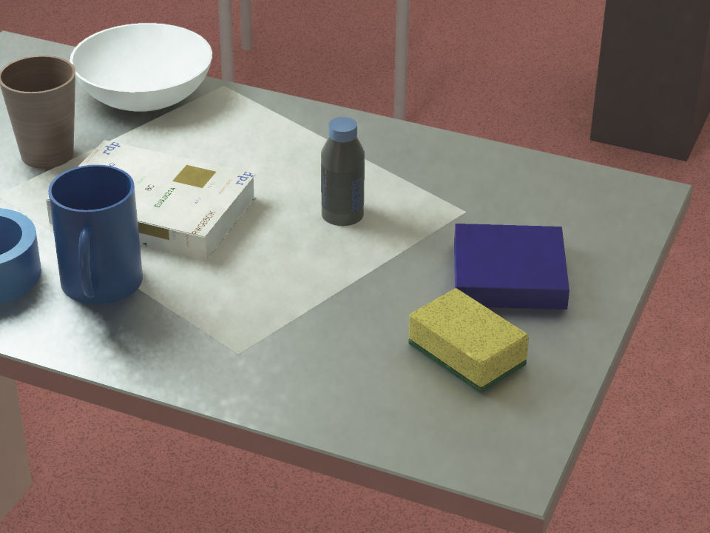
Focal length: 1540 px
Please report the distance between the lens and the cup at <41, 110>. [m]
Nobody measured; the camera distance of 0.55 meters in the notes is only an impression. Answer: 1.69 meters
